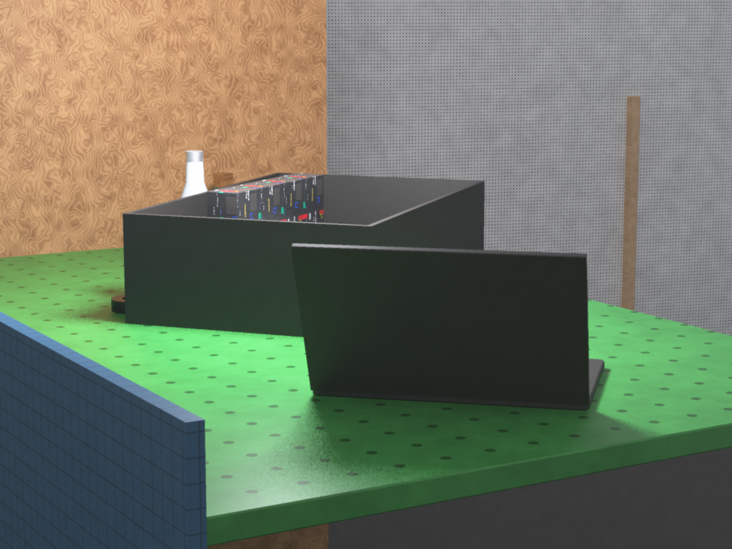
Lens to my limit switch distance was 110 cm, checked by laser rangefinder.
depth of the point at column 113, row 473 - 170 cm.
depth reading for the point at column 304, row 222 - 235 cm.
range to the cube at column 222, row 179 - 320 cm.
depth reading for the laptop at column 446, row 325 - 193 cm.
